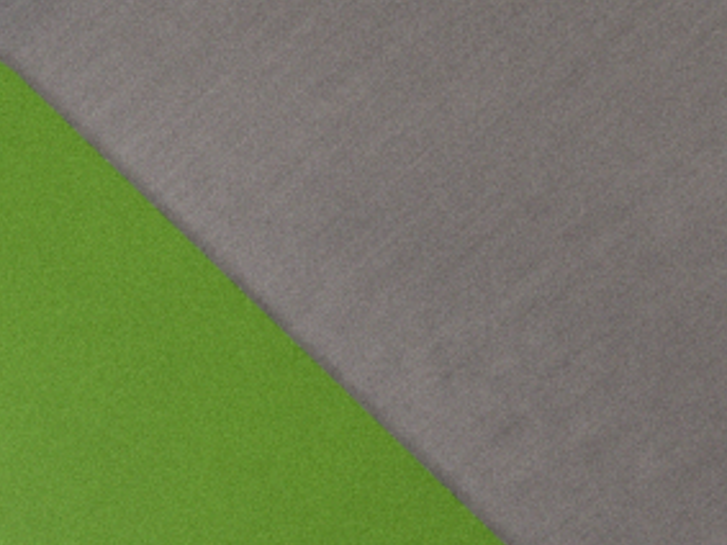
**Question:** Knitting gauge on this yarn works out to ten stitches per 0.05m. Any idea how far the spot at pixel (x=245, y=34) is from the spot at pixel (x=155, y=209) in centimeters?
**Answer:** They're about 4.9 cm apart.

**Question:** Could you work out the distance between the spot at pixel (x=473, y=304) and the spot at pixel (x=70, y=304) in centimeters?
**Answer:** Estimated: 10.1 cm.

